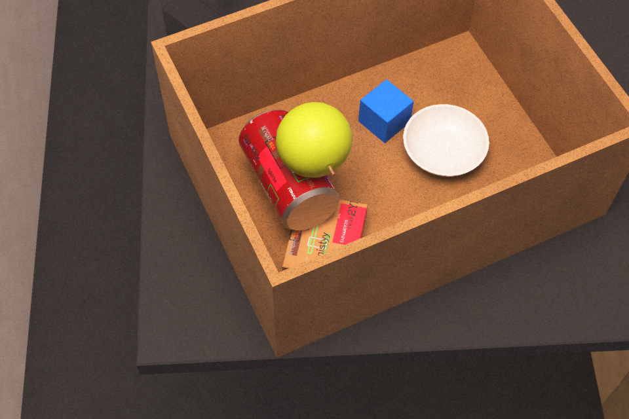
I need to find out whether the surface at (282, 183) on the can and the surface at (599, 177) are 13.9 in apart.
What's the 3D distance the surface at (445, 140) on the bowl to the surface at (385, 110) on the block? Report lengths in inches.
3.3
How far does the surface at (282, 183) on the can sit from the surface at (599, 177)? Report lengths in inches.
12.6
